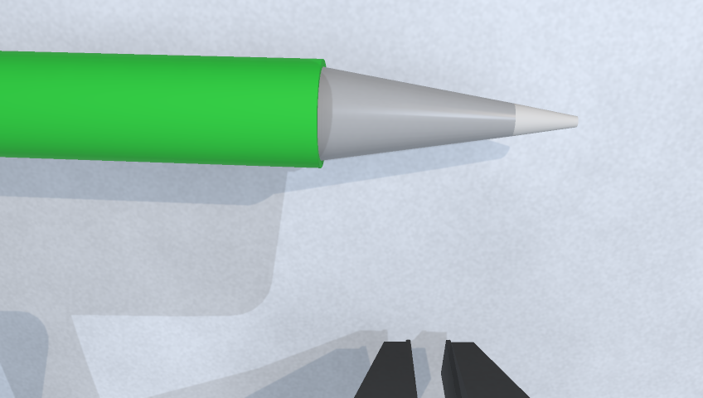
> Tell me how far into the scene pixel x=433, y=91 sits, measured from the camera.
around 8.4 centimetres
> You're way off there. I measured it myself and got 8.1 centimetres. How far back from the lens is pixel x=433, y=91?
8.1 centimetres
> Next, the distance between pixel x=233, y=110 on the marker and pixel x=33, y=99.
around 2.6 centimetres
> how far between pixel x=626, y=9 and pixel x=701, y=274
around 4.6 centimetres
